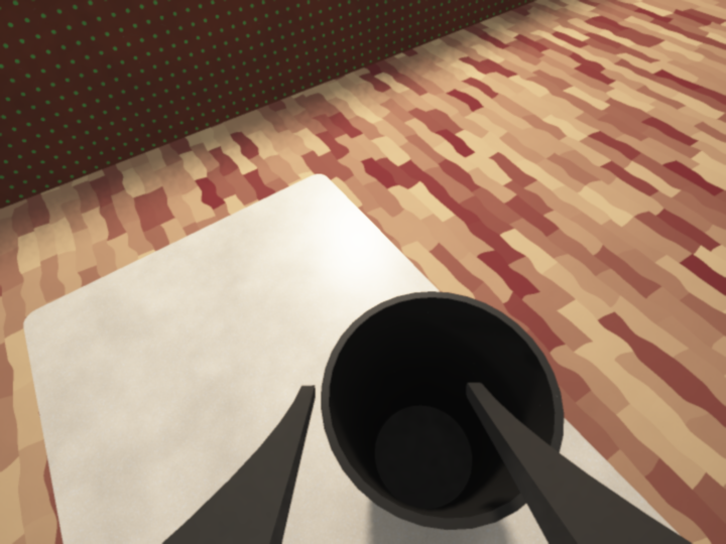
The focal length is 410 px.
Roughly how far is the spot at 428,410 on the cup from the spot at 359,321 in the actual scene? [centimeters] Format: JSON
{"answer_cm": 10.6}
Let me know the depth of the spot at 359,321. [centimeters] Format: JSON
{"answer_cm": 16.5}
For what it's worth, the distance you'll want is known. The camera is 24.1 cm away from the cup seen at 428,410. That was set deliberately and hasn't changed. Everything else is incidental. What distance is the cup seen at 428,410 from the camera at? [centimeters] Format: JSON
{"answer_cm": 24.1}
